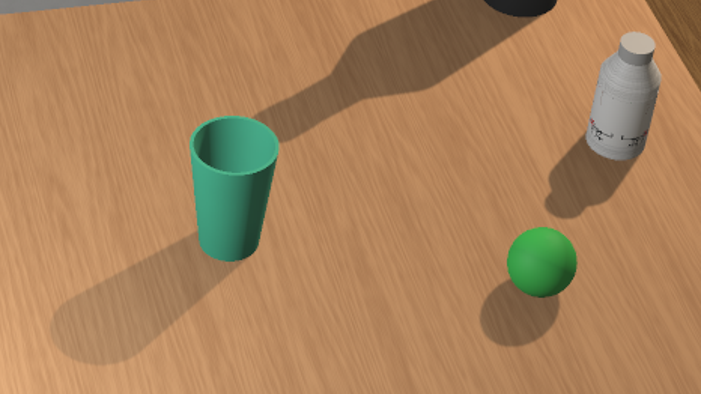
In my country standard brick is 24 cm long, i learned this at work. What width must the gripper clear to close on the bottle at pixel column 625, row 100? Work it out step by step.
Depth: about 171.6 cm
Edges: (597, 88), (655, 103)
Span in the image = sqrt((655 - 597)^2 + (103 - 88)^2) = 60 px
Focal length: about 2000 px
Real span = depth * span in the image / focal length = 171.6 * 60 / 2000 = 5.1 cm
